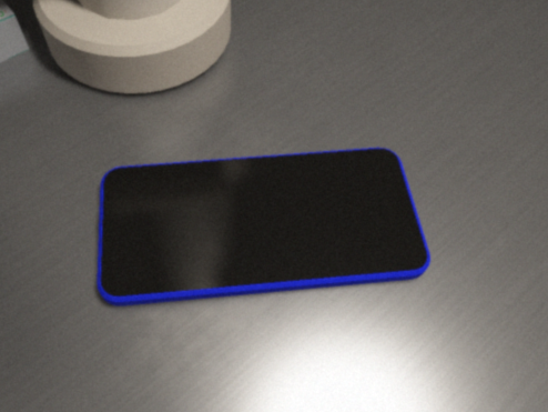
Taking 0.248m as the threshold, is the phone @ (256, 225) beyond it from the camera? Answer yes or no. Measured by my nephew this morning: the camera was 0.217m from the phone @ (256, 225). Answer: no
